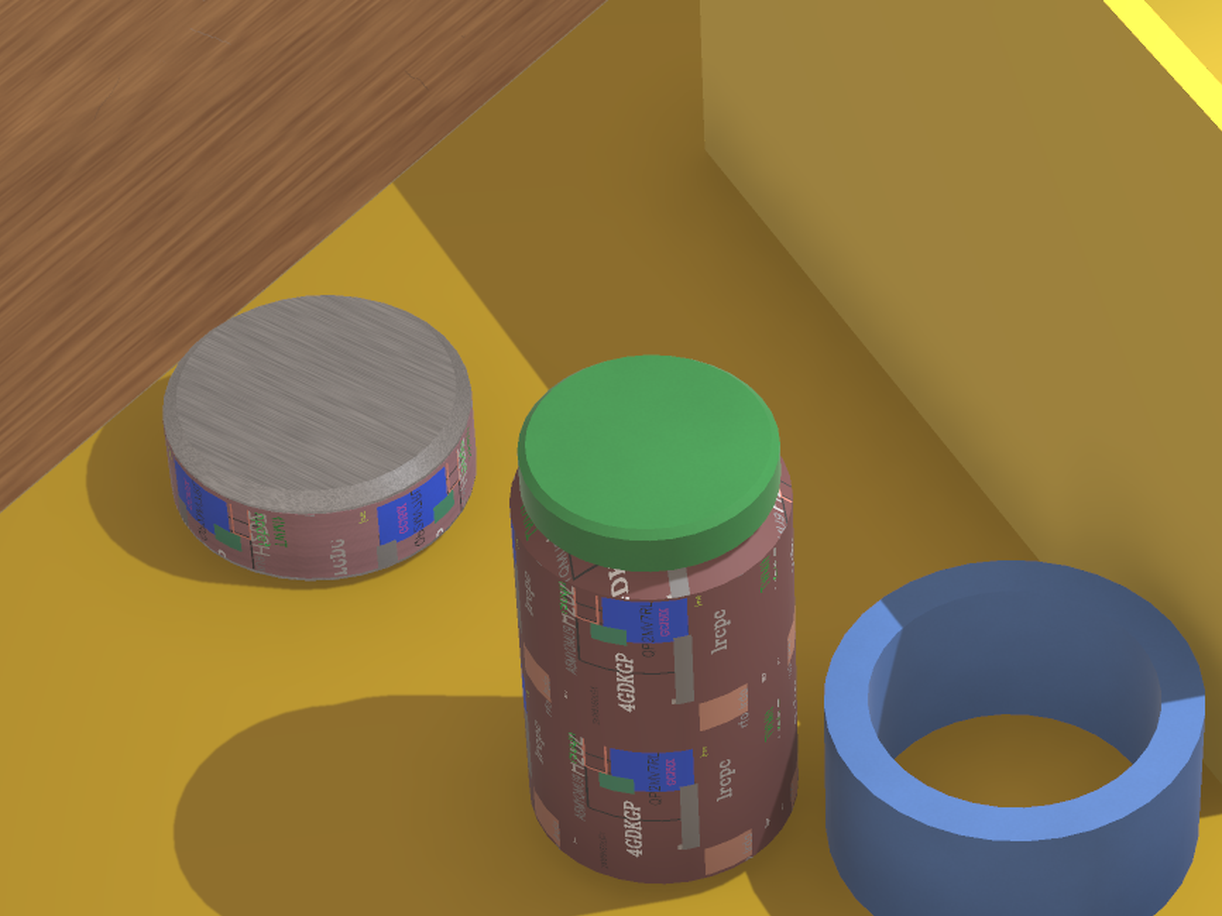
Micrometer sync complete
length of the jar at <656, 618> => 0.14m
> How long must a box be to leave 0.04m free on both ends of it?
0.22m
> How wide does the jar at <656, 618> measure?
about 0.07m
